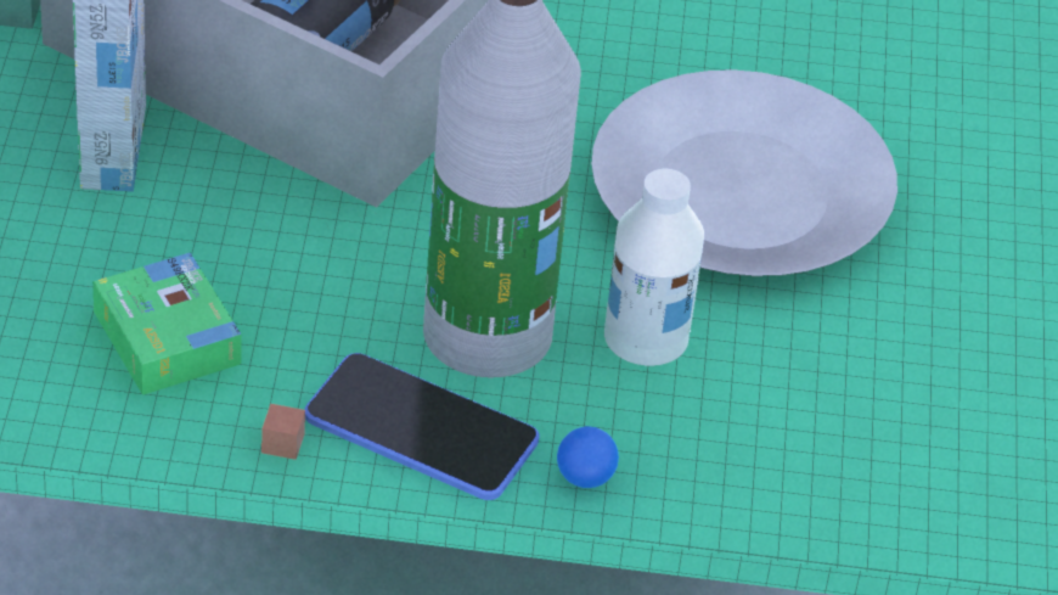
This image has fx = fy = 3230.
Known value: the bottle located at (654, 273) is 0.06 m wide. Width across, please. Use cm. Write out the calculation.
True size ≈ 6.0 cm (your figure)
Answer: 6.0 cm
